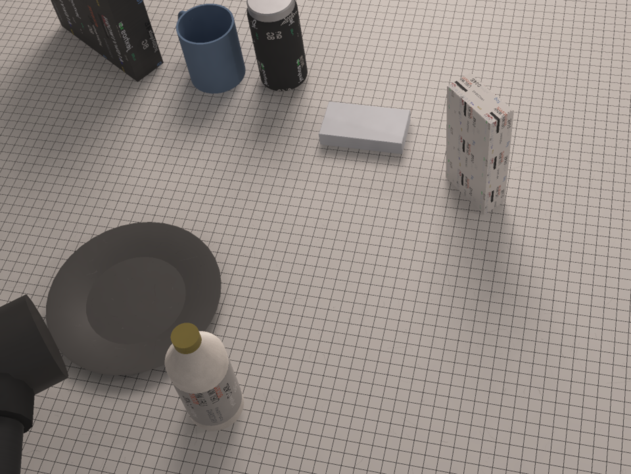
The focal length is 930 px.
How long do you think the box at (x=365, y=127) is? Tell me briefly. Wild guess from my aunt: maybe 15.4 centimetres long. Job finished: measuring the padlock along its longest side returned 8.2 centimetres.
12 centimetres or so.
